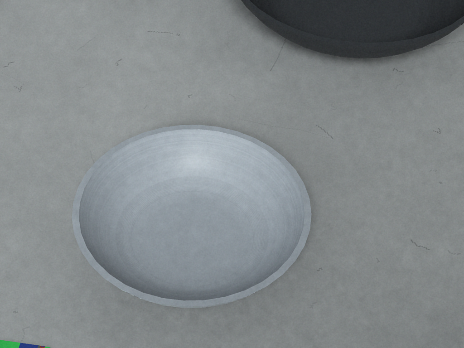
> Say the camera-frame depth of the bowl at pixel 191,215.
46.3 cm
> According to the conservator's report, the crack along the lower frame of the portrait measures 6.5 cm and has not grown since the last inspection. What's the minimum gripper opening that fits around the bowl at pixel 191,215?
10.4 cm
